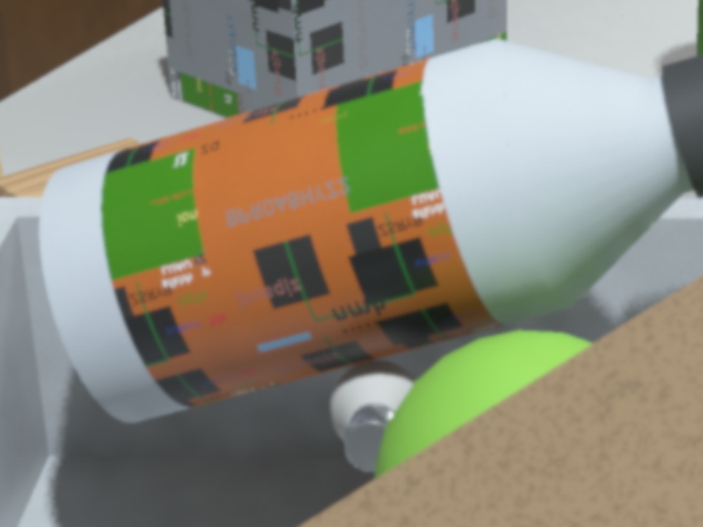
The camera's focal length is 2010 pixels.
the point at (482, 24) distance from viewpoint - 79cm.
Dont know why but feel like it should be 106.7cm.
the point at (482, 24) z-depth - 79cm.
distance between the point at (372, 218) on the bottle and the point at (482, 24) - 38.3cm.
